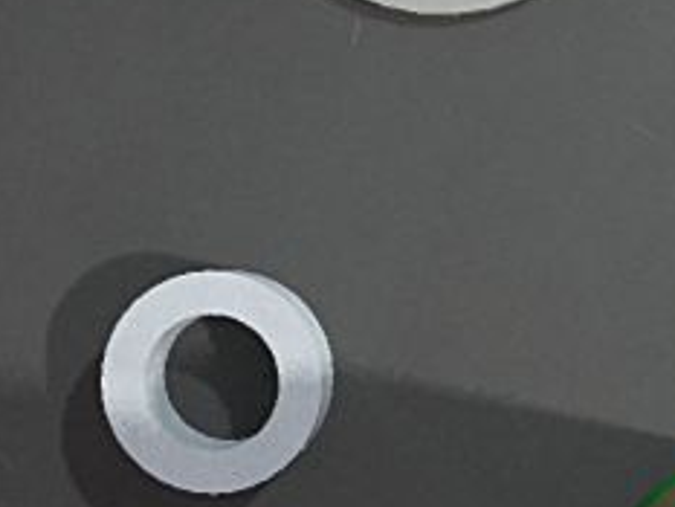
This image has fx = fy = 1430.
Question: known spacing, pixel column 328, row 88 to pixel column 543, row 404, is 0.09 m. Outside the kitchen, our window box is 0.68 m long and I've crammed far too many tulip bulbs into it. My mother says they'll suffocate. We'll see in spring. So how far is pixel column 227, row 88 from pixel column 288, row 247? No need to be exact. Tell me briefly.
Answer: Straight line: 0.04 m.

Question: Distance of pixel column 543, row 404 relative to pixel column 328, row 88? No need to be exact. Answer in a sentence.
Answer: No need to estimate: it's 0.09 m.

